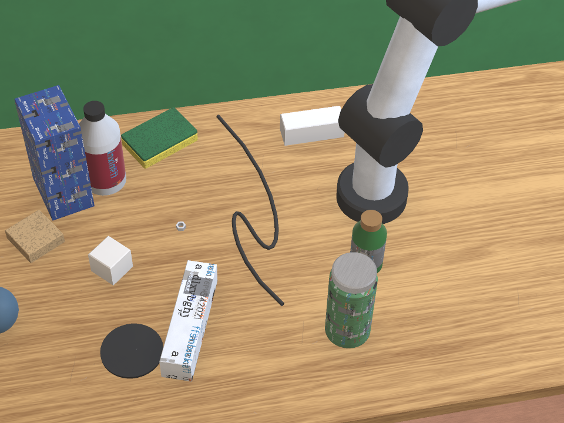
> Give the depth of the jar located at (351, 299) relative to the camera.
Around 1.47m.
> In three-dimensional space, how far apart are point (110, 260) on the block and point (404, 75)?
Around 0.49m.
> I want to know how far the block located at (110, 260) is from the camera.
Around 1.61m.
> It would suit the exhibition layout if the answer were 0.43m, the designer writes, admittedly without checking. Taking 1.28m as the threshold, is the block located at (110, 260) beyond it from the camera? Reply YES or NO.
YES.
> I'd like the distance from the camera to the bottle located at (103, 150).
Around 1.66m.
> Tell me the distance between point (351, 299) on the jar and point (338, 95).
Around 0.51m.
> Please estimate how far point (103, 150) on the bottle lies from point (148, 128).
Around 0.15m.
